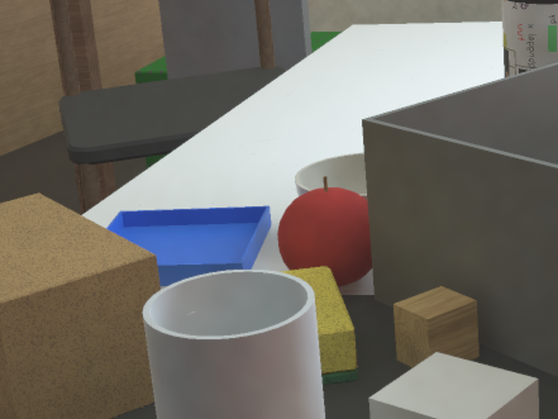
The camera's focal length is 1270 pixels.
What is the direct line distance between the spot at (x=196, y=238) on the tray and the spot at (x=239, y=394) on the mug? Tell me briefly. Somewhere around 416 mm.
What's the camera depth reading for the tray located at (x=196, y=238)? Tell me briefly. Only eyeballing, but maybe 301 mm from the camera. 952 mm from the camera.
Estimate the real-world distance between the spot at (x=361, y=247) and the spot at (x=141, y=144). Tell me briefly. I'd say 1277 mm.
